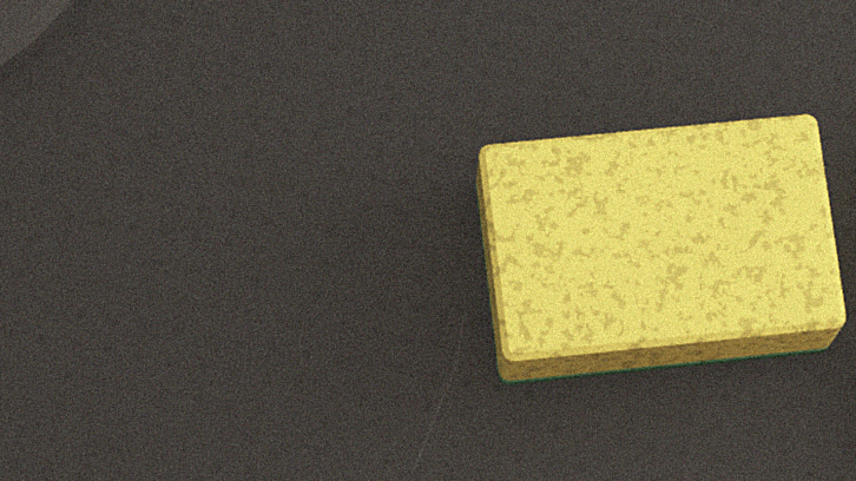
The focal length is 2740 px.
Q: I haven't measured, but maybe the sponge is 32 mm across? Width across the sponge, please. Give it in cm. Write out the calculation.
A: Distance ≈ 88.9 cm
Opposite edges: (647, 130), (672, 368)
Span in pixels = √((672 - 647)² + (368 - 130)²) = 239 px
Physical span = distance × span in pixels / focal length = 88.9 × 239 / 2740 = 7.8 cm
